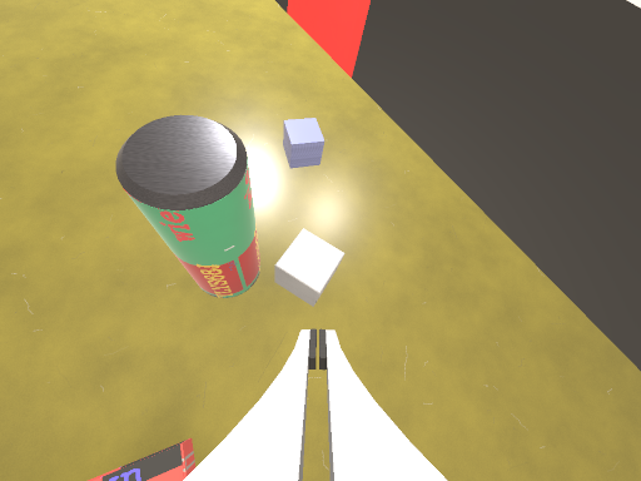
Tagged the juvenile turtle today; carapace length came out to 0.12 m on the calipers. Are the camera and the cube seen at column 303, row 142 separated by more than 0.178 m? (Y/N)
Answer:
Y
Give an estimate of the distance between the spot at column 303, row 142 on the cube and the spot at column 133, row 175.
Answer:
Around 0.184 m
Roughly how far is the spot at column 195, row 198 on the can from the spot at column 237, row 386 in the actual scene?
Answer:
Around 0.148 m
